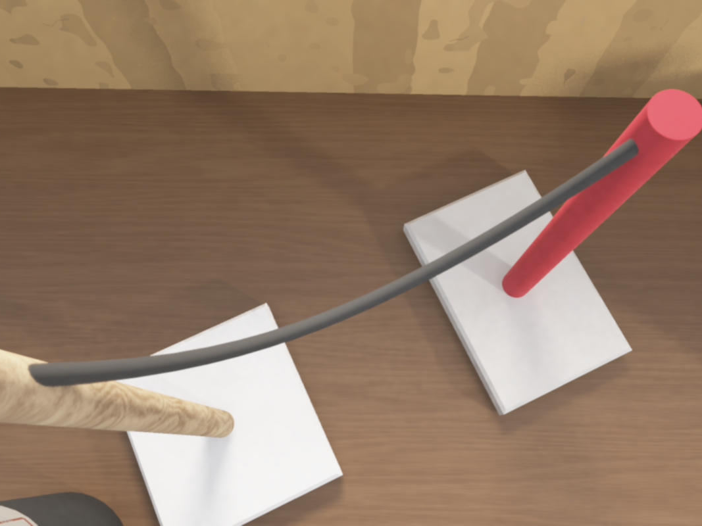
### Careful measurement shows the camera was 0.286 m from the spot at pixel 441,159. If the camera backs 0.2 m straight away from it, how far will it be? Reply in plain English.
It works out to 0.486 m.

